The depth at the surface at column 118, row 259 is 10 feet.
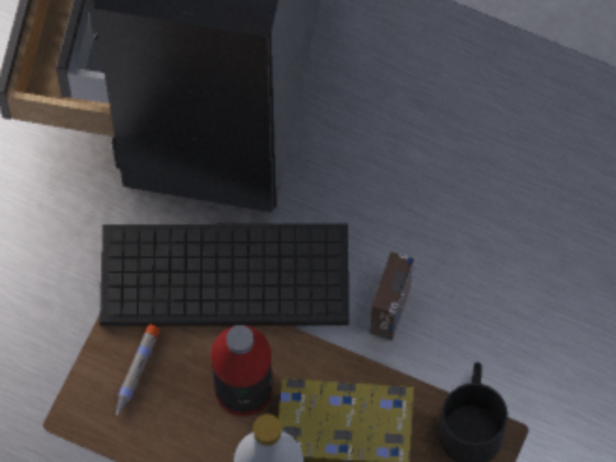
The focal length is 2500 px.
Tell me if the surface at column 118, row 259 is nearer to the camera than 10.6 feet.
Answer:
yes
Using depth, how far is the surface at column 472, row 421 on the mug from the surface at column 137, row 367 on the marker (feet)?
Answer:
1.3
